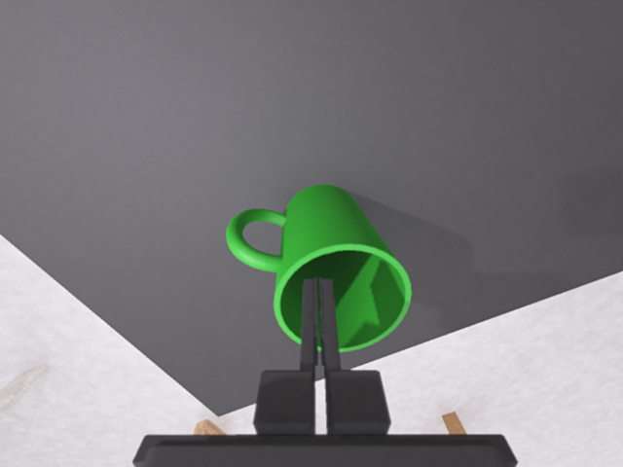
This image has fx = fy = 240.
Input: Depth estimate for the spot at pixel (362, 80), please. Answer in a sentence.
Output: The distance between the lens and the spot at pixel (362, 80) is 0.182 m.
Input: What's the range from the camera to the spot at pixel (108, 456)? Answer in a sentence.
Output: Measured from the camera, the spot at pixel (108, 456) is 1.502 m away.
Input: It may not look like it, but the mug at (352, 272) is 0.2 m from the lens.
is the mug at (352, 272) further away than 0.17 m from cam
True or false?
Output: true
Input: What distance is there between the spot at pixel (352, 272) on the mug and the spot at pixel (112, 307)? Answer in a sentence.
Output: From the spot at pixel (352, 272) on the mug to the spot at pixel (112, 307) it is 0.258 m.
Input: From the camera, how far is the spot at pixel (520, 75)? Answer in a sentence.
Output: The z-distance from the camera to the spot at pixel (520, 75) is 0.187 m.
